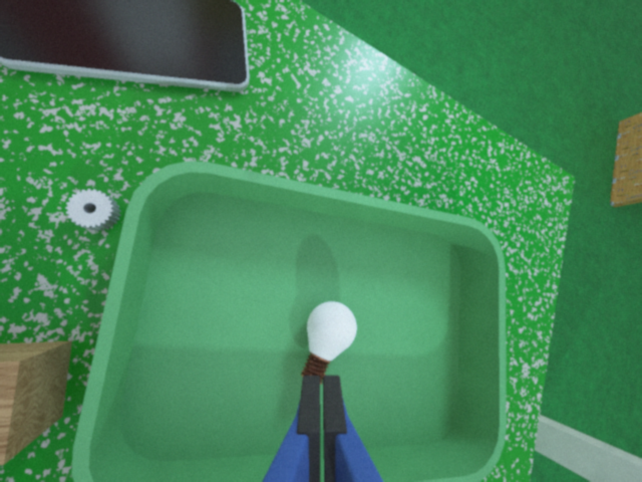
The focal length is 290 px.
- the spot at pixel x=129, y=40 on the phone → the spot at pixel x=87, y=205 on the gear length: 4.9 inches
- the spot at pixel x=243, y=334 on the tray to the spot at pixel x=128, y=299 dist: 3 inches
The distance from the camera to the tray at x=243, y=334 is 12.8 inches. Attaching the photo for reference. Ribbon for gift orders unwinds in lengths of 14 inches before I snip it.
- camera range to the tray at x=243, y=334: 12.8 inches
